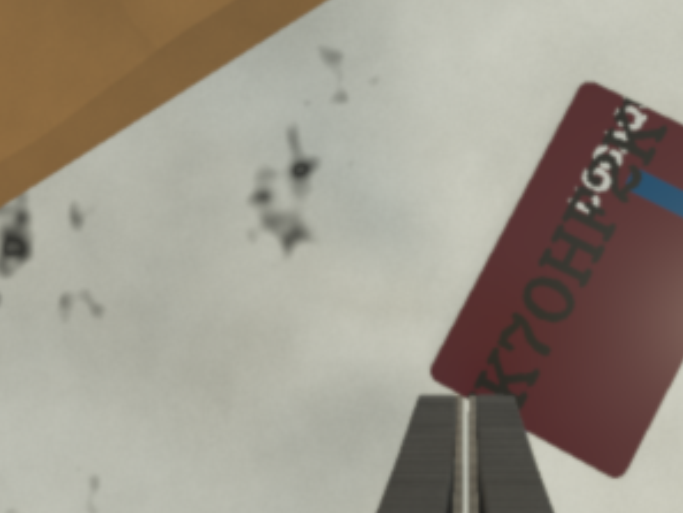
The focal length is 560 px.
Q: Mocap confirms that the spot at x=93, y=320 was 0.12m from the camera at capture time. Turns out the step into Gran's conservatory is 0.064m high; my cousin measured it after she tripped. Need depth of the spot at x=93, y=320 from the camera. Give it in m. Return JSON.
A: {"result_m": 0.12}
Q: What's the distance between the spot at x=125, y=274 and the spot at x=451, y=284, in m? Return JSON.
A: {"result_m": 0.063}
